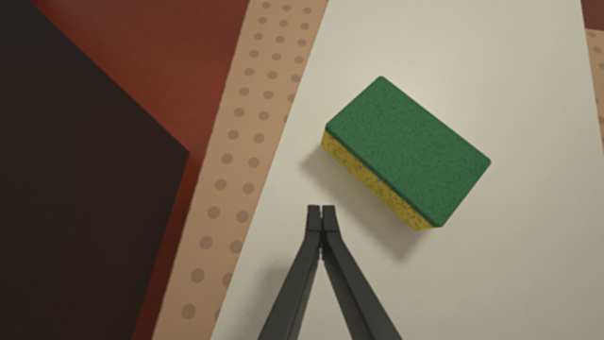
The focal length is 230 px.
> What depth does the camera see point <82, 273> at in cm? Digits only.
49.7
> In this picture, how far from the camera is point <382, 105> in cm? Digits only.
18.1
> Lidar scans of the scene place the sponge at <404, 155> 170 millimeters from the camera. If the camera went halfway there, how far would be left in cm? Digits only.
8.5
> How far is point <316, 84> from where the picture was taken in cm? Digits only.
23
